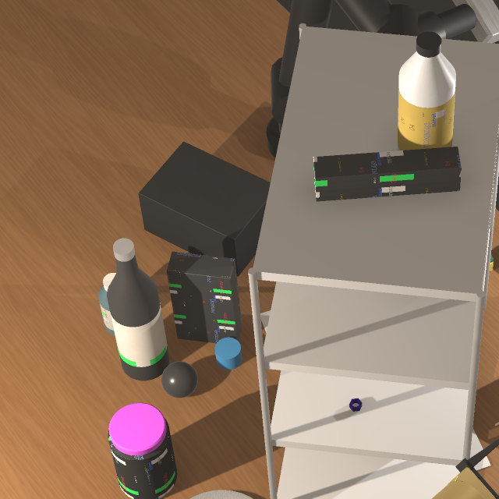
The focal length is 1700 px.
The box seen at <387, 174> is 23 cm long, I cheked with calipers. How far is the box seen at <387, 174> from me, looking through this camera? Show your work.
True span ≈ 23.0 cm (from the question)
Edge pixels: (314, 179), (461, 168)
Apparent span = √((461 - 314)² + (179 - 168)²) = 147 px
Depth = focal length · true span / apparent span = 1700 · 23.0 / 147 = 266.0 cm
